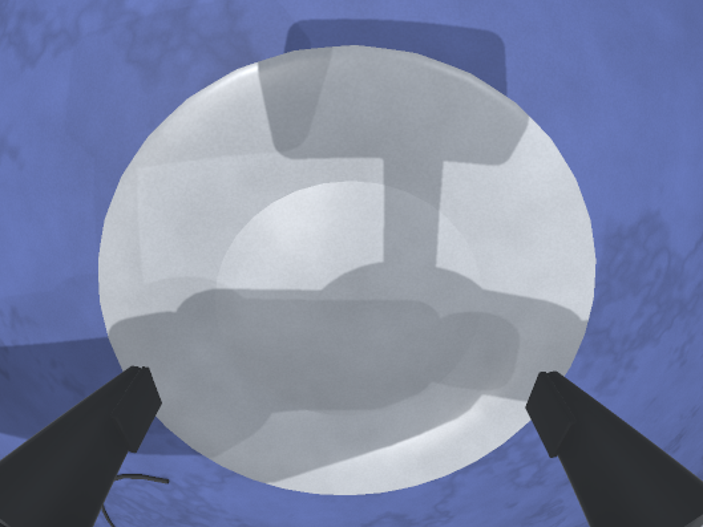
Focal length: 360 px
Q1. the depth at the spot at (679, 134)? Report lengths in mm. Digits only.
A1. 97

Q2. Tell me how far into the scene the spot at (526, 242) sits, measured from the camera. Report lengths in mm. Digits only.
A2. 100

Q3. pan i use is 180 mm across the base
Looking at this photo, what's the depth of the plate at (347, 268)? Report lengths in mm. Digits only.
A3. 110

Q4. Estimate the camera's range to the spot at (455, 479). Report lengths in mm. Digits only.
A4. 162

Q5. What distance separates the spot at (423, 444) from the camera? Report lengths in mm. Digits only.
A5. 130

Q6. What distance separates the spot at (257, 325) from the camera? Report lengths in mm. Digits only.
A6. 116

